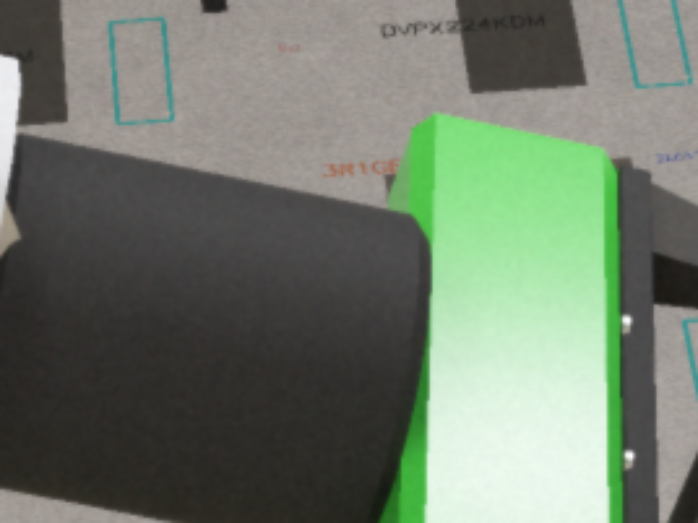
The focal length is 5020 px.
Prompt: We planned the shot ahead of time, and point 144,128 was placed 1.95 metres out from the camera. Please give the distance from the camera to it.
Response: 1.95 metres

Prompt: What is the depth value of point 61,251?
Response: 0.651 metres

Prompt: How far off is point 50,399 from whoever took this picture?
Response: 0.651 metres

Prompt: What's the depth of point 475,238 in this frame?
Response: 0.691 metres

